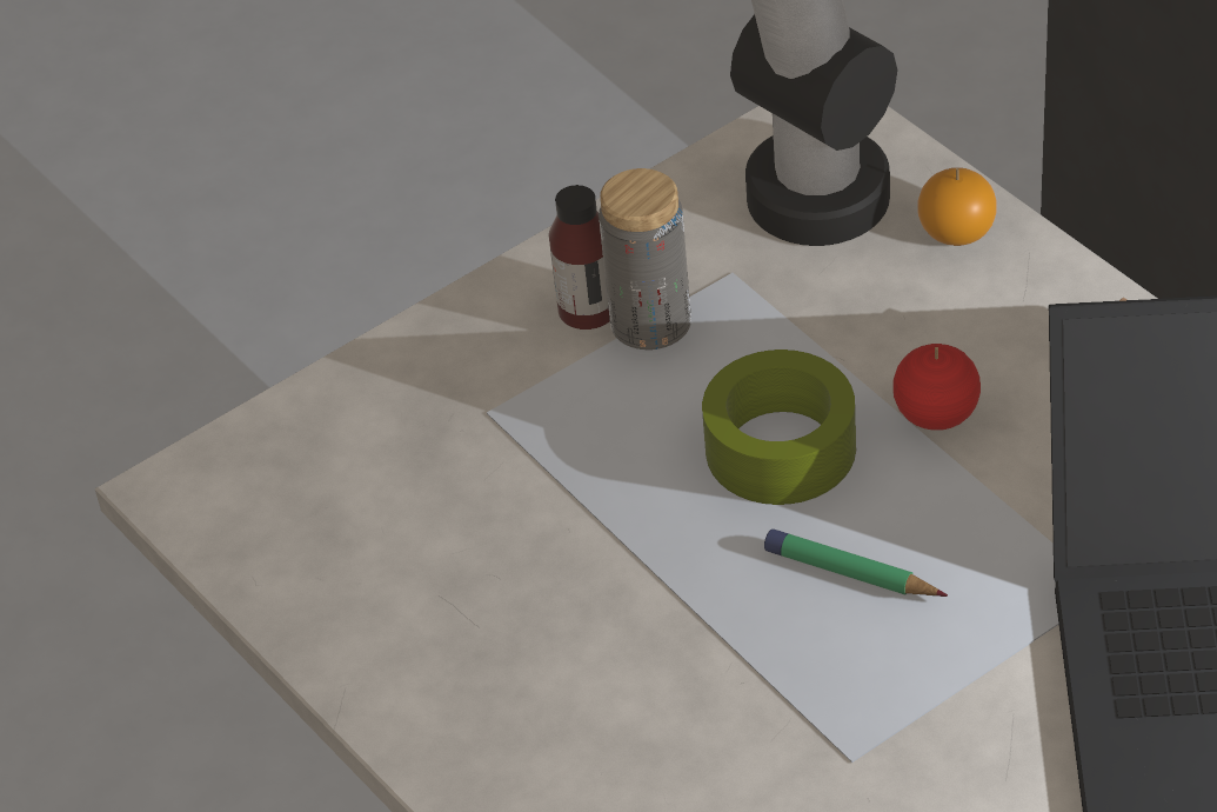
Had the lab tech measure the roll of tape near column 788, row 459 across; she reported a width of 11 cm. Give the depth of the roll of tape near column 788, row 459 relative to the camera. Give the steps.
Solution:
Physical span = 11.0 cm (as stated)
Opposite edges: (703, 427), (855, 427)
Span in the image = 855 - 703 = 152 px
Focal length ≈ 3030 px
Distance = focal length × physical span / span in the image = 3030 × 11.0 / 152 = 219.3 cm
